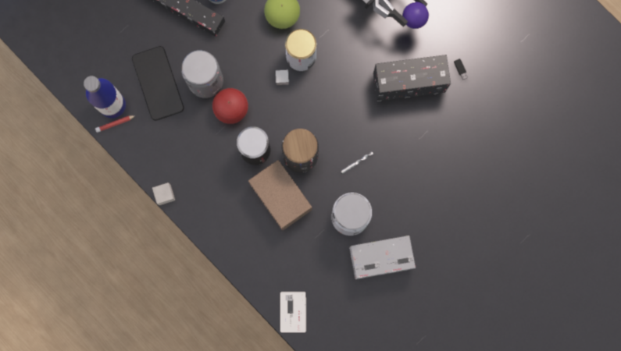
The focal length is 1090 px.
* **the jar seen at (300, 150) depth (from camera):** 2.24 meters
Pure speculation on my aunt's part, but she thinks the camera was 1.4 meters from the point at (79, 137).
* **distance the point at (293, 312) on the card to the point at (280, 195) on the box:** 0.26 meters
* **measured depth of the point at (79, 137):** 3.04 meters
